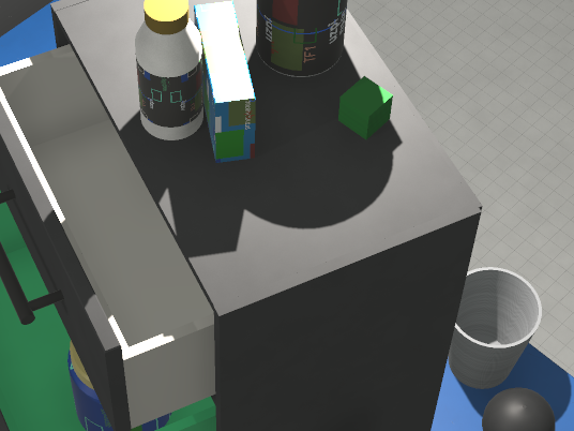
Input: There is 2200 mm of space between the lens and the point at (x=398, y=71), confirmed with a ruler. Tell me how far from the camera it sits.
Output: 2200 mm.
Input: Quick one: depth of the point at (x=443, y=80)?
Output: Approximately 2192 mm.
